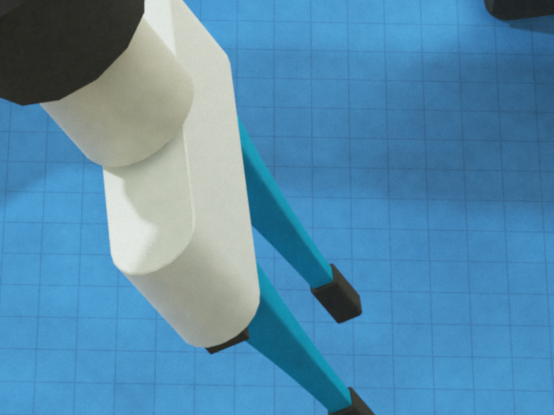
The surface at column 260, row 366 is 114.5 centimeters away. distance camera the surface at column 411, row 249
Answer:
About 117.6 centimeters
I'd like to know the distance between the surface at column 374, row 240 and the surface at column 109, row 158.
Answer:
About 32.5 centimeters
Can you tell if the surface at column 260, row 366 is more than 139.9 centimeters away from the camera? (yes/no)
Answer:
No
